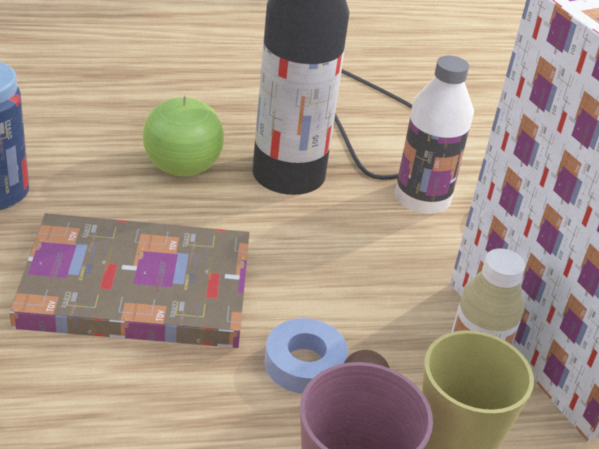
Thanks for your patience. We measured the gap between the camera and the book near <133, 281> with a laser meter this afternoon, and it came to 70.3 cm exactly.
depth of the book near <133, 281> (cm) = 70.3
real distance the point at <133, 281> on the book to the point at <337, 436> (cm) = 19.9
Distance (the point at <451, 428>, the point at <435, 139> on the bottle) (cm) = 28
